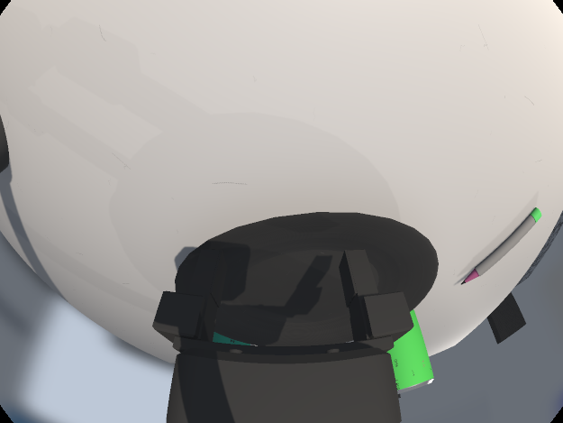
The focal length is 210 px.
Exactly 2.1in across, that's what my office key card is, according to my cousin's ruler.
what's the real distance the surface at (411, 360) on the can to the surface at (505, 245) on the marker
6.9in
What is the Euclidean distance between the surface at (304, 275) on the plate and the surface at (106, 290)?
11.4in
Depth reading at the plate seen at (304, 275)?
6.5in
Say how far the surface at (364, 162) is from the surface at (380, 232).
1.6in
